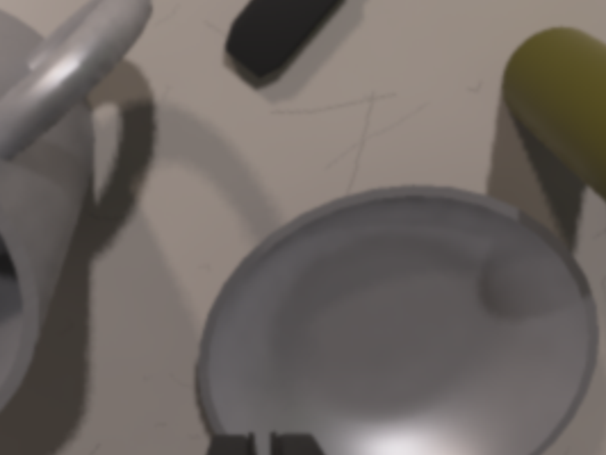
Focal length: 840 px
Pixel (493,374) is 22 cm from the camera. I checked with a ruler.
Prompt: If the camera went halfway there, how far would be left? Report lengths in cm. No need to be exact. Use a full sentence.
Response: That comes to 11 cm.

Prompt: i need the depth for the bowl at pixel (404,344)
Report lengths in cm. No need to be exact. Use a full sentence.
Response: The bowl at pixel (404,344) sits 22 cm from the camera.

